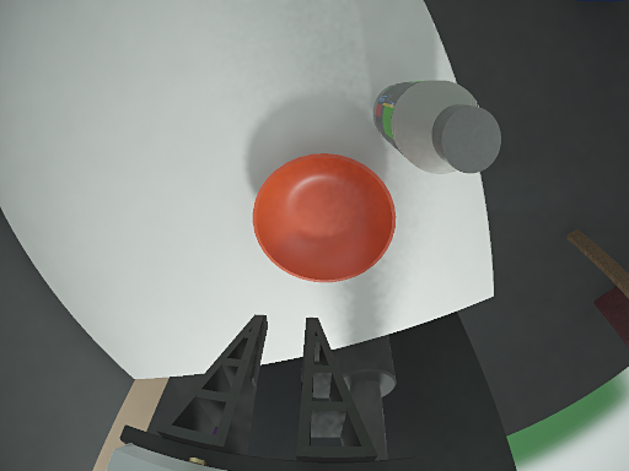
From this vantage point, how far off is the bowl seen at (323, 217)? 256 mm
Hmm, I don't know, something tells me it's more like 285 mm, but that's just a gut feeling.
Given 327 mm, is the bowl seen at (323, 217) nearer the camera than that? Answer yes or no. yes
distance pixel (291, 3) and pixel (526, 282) 1856 mm
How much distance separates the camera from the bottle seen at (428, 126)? 120 mm
